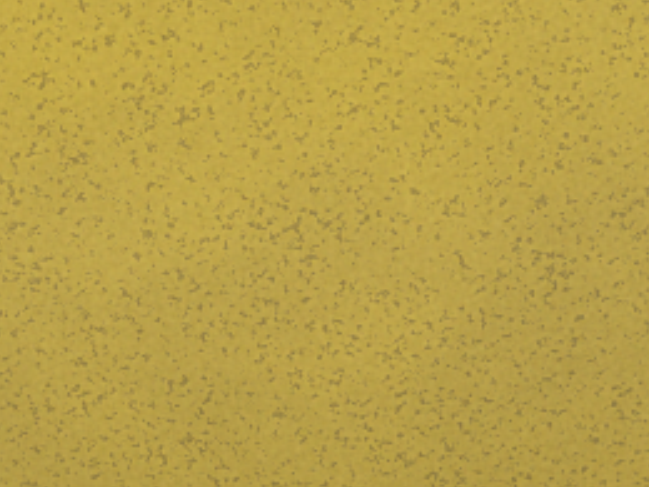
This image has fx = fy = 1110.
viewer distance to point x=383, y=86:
142 mm
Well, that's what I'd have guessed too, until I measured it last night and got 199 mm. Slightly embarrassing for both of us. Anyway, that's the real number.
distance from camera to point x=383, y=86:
199 mm
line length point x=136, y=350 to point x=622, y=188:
99 mm
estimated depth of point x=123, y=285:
216 mm
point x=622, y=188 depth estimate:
213 mm
